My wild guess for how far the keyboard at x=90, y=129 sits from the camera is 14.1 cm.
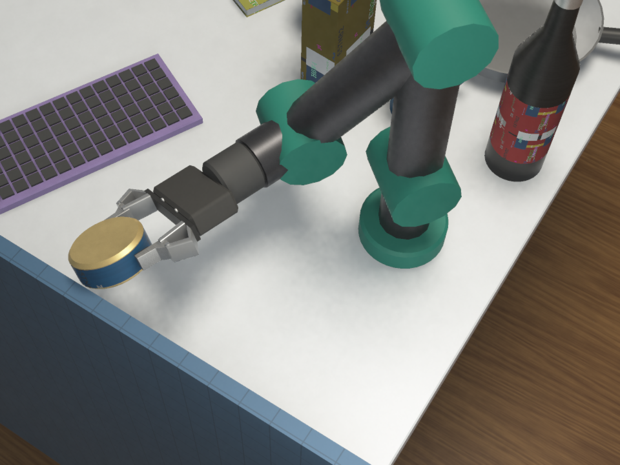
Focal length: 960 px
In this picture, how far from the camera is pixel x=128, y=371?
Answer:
The camera is separated from pixel x=128, y=371 by 108.7 cm.
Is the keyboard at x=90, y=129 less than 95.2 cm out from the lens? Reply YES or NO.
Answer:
NO.
